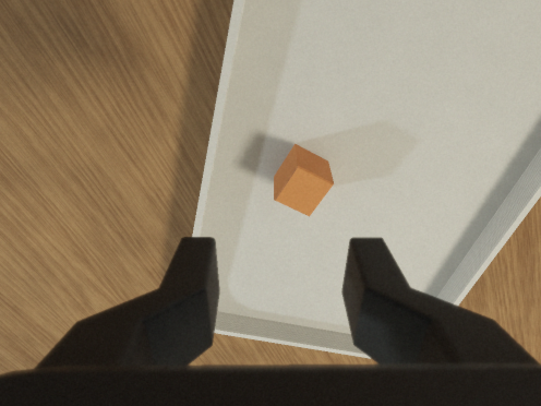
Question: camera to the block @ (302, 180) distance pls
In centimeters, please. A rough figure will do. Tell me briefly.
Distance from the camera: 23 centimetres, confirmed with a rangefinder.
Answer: 23 centimetres.

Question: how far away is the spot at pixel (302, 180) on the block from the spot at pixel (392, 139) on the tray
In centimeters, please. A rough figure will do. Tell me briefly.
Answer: It comes to 7 centimetres.

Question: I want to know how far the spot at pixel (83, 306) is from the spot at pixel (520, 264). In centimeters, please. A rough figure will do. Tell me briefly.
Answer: 37 centimetres

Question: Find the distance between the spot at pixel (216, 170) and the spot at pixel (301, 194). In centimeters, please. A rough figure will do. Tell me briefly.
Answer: I get 6 centimetres.

